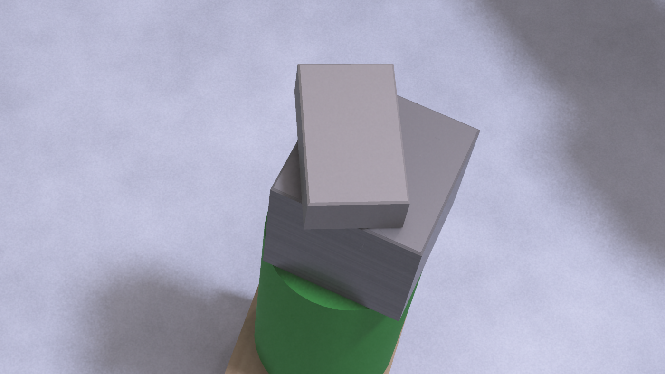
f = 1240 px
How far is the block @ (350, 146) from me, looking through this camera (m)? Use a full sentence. The block @ (350, 146) has a depth from the camera of 0.297 m.
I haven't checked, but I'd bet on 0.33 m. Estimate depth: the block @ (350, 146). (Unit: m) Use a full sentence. Measured from the camera, the block @ (350, 146) is 0.297 m away.
